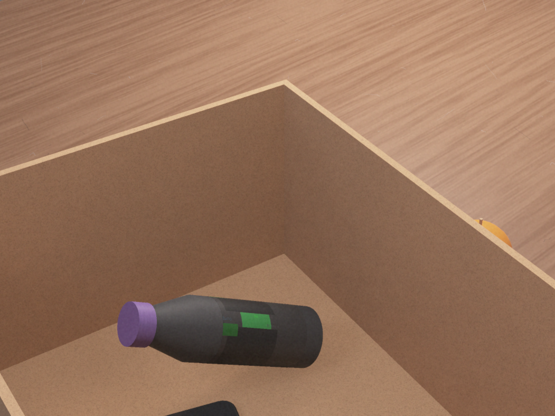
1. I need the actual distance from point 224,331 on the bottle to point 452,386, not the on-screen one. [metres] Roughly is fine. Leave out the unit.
0.17
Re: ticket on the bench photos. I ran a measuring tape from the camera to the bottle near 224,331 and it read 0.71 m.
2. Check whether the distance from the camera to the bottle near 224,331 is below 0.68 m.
No
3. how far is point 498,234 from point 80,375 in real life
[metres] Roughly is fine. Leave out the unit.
0.37
